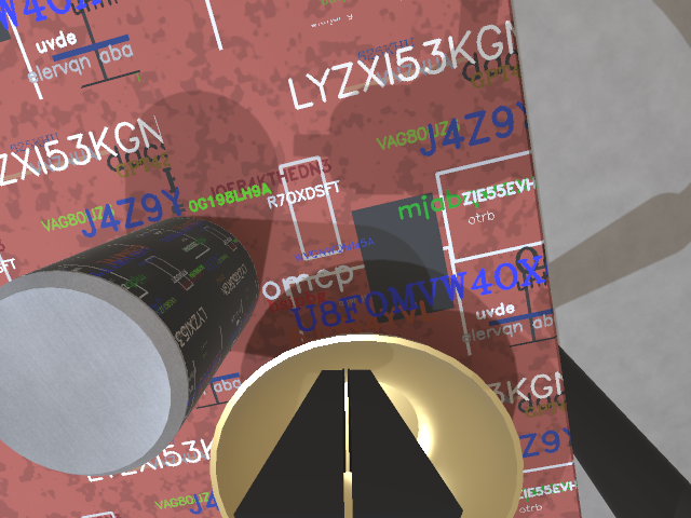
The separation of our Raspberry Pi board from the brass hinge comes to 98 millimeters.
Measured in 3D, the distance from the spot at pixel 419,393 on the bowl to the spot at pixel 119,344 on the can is 169 millimeters.
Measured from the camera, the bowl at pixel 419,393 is 258 millimeters away.
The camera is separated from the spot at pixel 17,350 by 142 millimeters.
